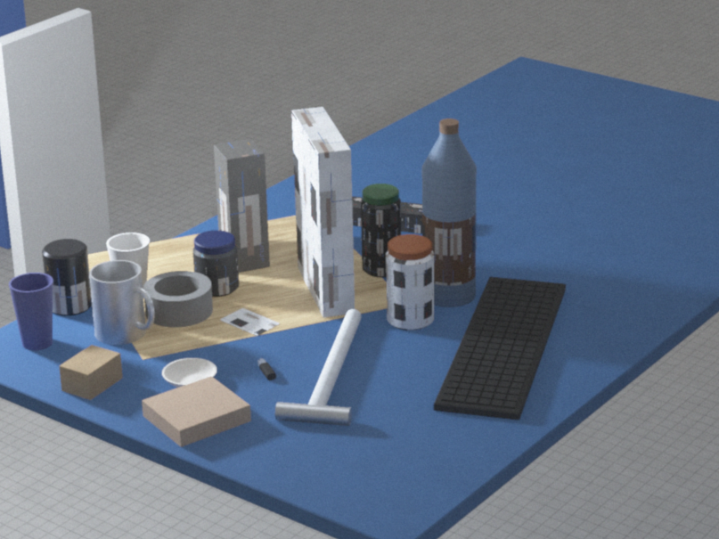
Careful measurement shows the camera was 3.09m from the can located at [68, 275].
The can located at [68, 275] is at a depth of 3.09m.
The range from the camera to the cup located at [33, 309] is 2.98m.
